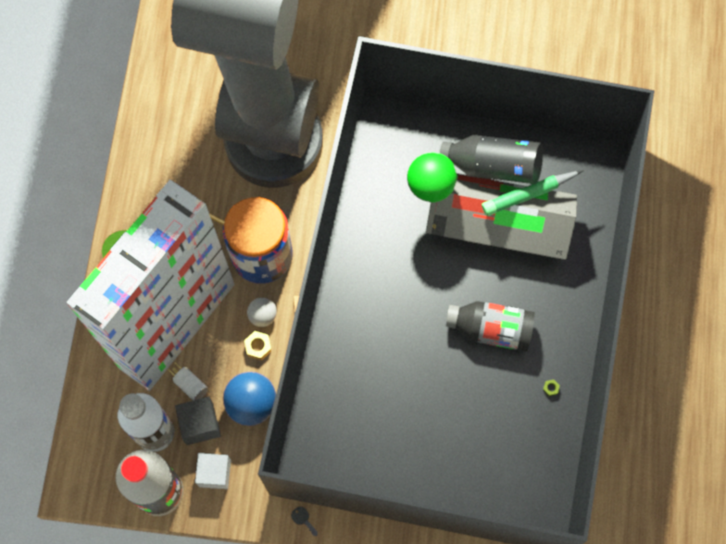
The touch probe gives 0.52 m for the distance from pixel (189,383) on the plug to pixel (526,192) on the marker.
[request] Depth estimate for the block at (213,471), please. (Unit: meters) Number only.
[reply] 1.7
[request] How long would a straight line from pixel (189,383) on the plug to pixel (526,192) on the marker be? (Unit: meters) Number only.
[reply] 0.52
